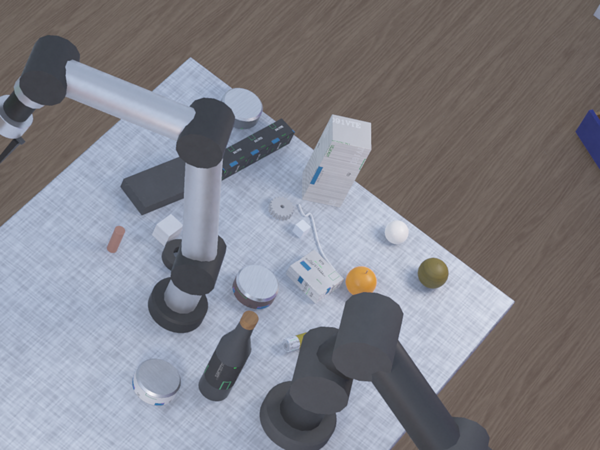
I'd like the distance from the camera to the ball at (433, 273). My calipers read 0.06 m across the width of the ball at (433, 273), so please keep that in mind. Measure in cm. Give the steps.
True span ≈ 6.0 cm (your figure)
Edges: (422, 262), (443, 283)
Span in the image = √((443 − 422)² + (283 − 262)²) = 30 px
Focal length ≈ 2520 px
Distance from the camera = focal length × true span ÷ span in the image = 2520 × 6.0 ÷ 30 = 504.0 cm
